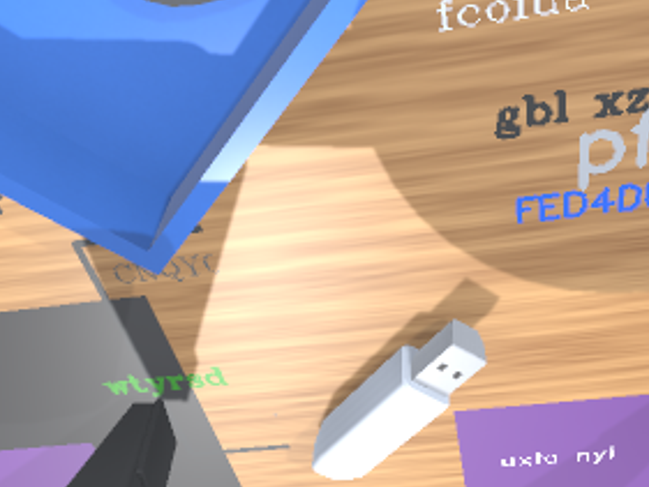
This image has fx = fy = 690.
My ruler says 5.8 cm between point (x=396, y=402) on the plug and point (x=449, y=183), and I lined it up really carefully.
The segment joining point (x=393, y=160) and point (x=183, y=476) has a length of 13.5 cm.
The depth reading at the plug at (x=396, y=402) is 17.1 cm.
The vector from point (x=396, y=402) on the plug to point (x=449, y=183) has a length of 5.8 cm.
